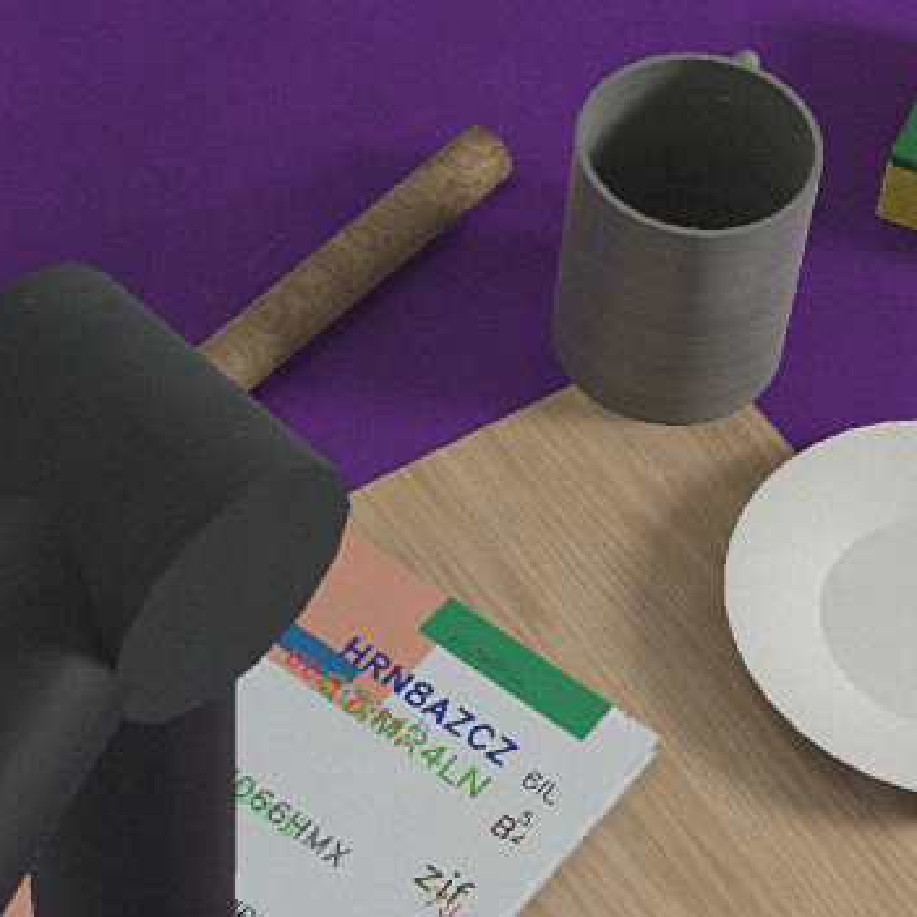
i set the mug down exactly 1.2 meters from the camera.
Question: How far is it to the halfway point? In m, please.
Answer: 0.6

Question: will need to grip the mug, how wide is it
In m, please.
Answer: 0.09

